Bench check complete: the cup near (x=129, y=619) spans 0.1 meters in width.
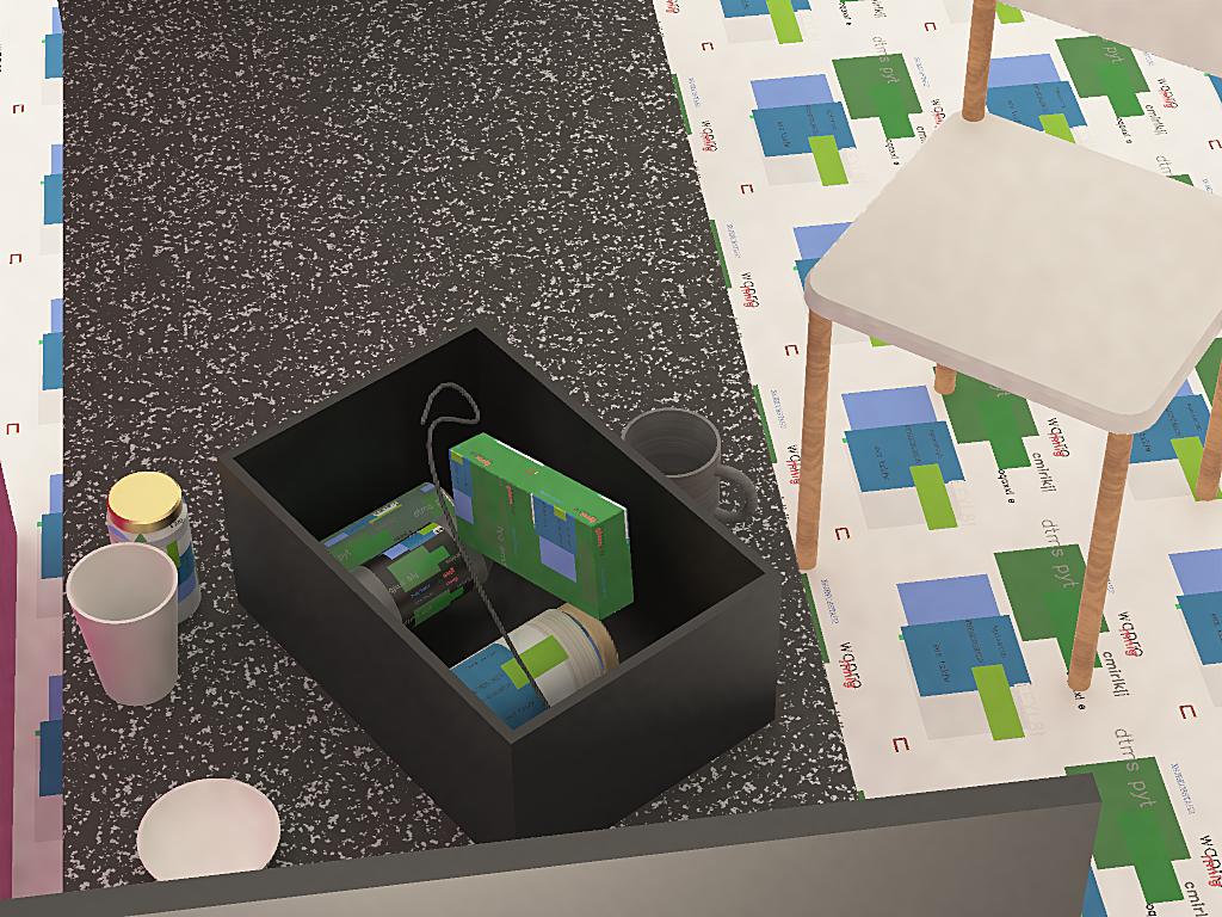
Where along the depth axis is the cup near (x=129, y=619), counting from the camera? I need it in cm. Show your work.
Actual size = 10.0 cm (given)
Opposite edges: (78, 623), (177, 623)
Apparent size = 177 - 78 = 99 px
Focal length ≈ 2780 px
Depth = focal length * actual size / apparent size = 2780 * 10.0 / 99 = 280.8 cm
